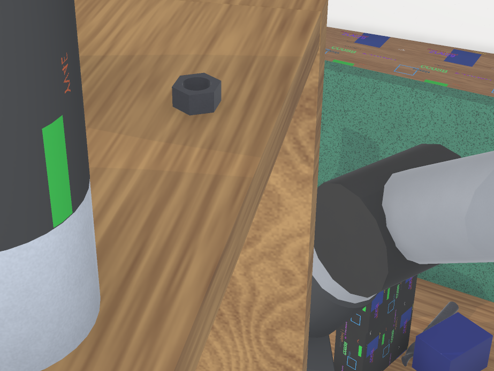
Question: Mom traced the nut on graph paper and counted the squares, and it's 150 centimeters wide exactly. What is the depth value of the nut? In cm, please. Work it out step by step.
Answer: 150 centimeters can't be right, so I'll go by the picture.
Physical span ≈ 1.8 cm
Edges: (172, 94), (221, 93)
Span in the image = √((221 − 172)² + (94 − 93)²) = 49 px
Focal length ≈ 970 px
Distance = focal length × physical span / span in the image = 970 × 1.8 / 49 = 35.6 cm
